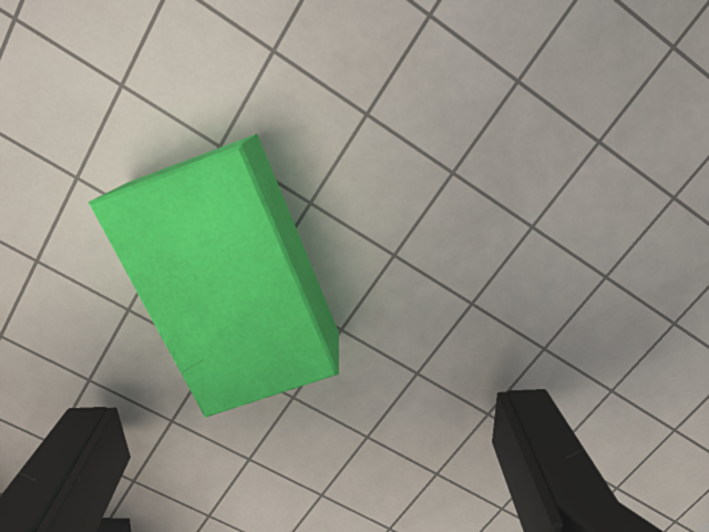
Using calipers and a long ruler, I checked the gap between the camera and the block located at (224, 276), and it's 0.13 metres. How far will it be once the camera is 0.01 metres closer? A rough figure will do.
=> 0.12 metres
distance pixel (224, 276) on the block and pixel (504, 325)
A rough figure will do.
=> 0.09 metres
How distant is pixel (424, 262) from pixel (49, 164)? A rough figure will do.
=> 0.11 metres
